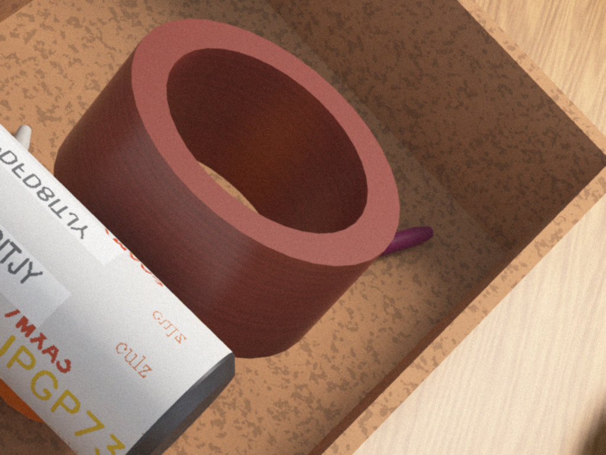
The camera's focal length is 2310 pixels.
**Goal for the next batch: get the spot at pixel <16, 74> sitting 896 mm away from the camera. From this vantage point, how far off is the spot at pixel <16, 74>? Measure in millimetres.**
roughly 818 mm

